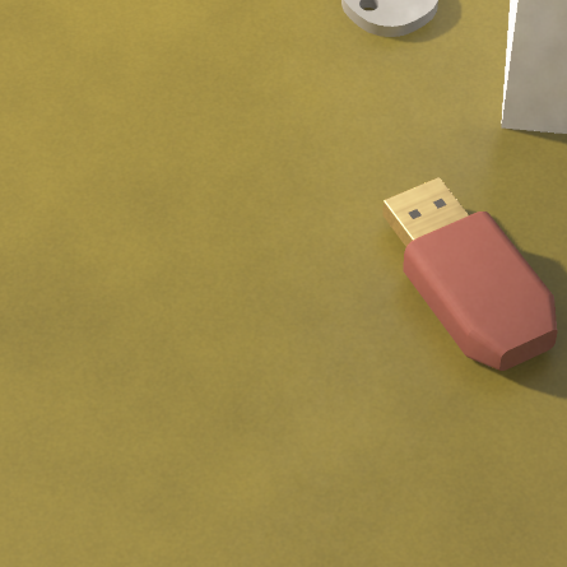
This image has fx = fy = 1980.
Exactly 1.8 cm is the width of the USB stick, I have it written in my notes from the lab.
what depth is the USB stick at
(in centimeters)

approximately 34.1 cm

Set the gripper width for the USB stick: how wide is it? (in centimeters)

1.8 cm

